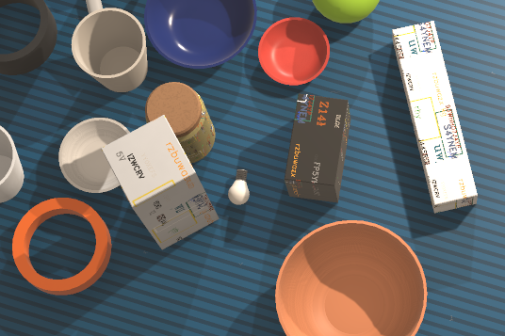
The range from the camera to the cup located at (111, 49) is 1.88 m.
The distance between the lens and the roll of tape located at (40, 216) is 1.81 m.
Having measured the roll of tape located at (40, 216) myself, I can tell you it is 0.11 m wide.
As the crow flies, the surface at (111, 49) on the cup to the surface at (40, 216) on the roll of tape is 0.21 m.
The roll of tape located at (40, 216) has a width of 0.11 m.
